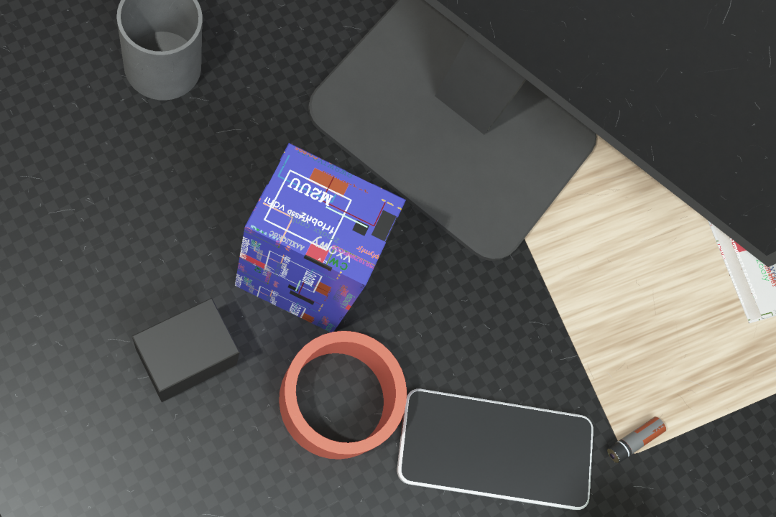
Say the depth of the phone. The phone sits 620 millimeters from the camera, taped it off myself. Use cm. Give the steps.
Depth = 62.0 cm (given)
No estimate is needed, so the answer is 62.0 cm.
